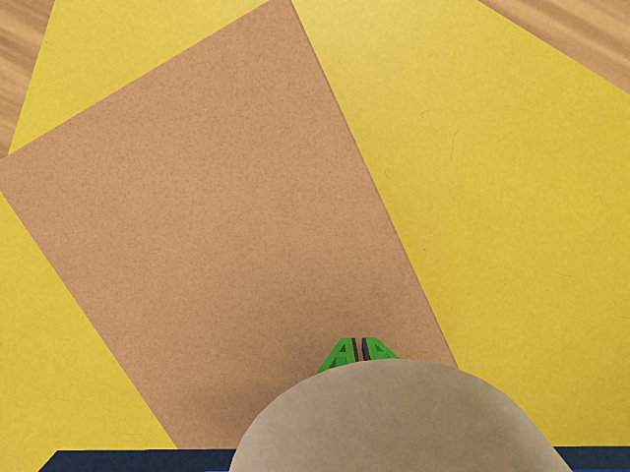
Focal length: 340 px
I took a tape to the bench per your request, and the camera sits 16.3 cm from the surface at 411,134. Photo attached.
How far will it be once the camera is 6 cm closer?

10.3 cm

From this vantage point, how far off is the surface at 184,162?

10.9 cm

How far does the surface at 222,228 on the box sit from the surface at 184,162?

2.4 cm

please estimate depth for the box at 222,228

11.3 cm

